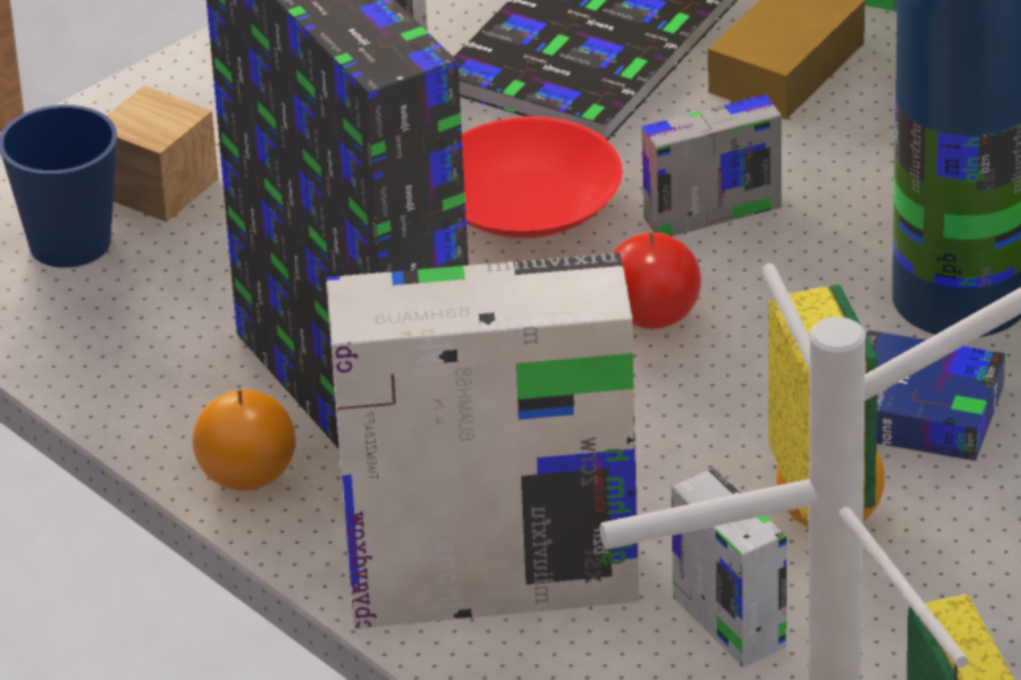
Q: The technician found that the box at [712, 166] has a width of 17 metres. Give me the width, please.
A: 17 metres can't be right. It looks like about 0.1 metres.
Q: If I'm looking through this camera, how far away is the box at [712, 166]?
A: 2.8 metres
